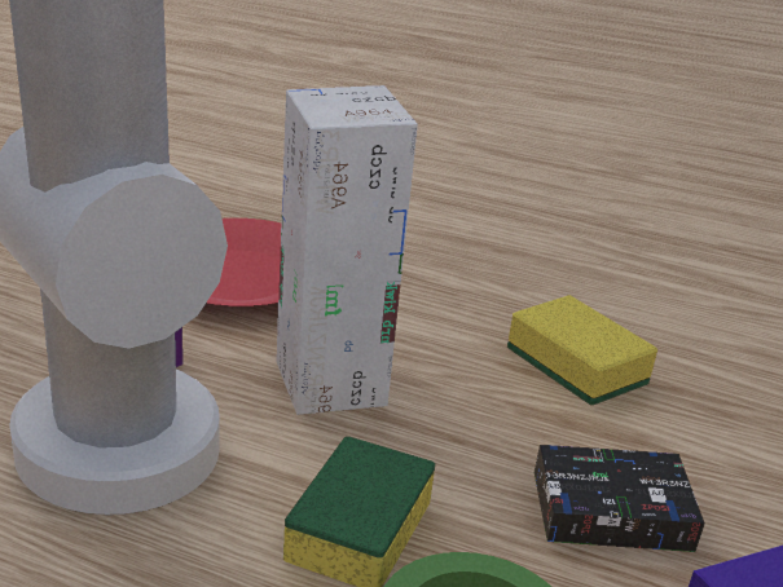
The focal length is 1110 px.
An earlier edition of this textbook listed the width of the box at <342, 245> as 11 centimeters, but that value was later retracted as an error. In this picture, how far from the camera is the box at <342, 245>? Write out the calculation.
True size: about 8.8 cm
Edges: (281, 248), (403, 252)
Size in the image = sqrt((403 - 281)^2 + (252 - 248)^2) = 122 px
Depth = focal length * true size / size in the image = 1110 * 8.8 / 122 = 80.1 cm
